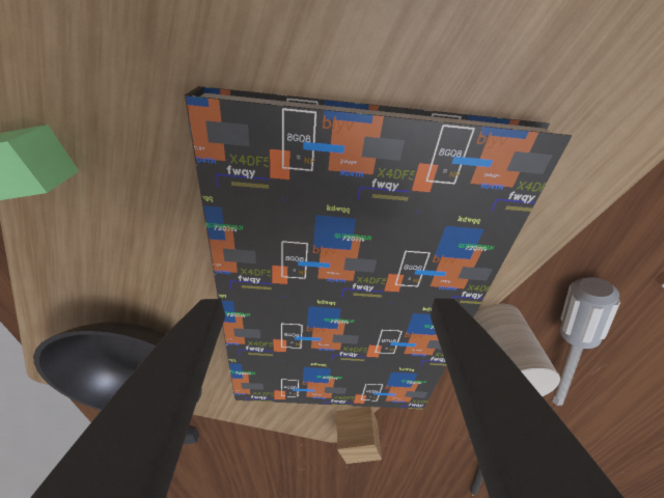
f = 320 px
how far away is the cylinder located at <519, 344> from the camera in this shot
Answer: 17.3 cm
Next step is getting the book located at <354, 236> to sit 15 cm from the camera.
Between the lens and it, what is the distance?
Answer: 14.7 cm
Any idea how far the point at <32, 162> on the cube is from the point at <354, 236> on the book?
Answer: 13.1 cm
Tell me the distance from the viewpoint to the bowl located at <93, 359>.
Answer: 22.1 cm
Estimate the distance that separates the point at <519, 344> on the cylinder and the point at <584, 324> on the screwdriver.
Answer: 4.3 cm
